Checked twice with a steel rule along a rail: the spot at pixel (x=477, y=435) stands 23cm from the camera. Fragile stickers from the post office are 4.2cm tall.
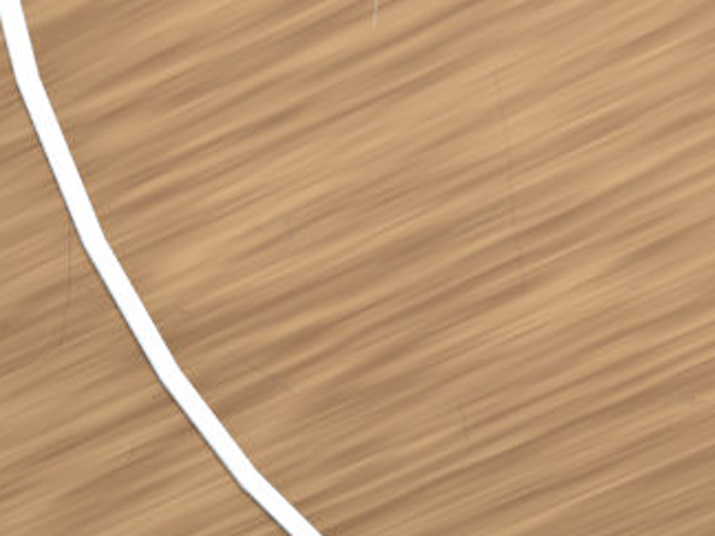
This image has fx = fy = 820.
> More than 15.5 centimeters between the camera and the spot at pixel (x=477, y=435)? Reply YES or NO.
YES
